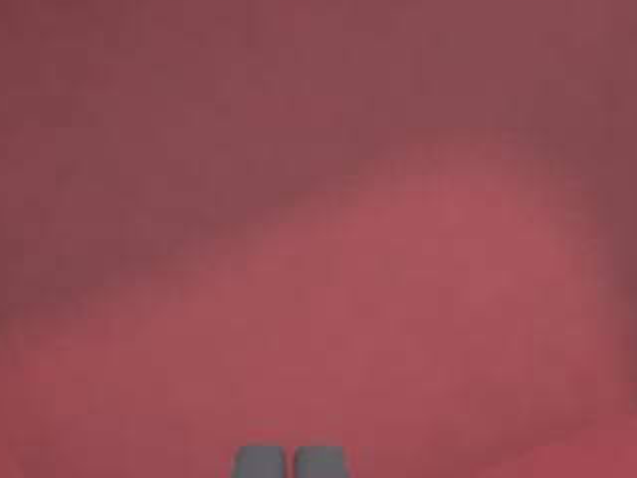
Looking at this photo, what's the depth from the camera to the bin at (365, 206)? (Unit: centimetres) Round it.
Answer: About 25 centimetres.
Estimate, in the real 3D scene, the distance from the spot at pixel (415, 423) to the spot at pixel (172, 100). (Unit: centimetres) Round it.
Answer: approx 14 centimetres
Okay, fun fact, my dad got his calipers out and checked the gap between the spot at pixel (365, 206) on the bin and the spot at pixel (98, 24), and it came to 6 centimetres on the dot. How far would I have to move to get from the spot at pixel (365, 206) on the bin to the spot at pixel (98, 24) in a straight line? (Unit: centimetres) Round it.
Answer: It's 6 centimetres.
